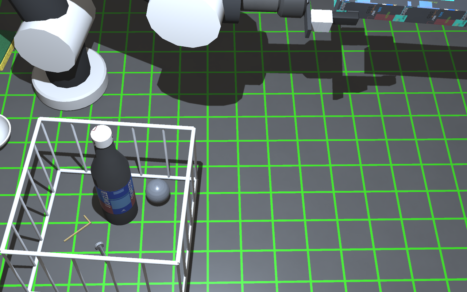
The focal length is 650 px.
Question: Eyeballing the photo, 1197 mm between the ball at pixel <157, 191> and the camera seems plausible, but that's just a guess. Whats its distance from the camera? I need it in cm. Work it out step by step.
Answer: Actual size ≈ 4.2 cm
Opposite edges: (145, 191), (169, 191)
Apparent size = 169 − 145 = 24 px
Distance from the camera = focal length × actual size ÷ apparent size = 650 × 4.2 ÷ 24 = 113.8 cm
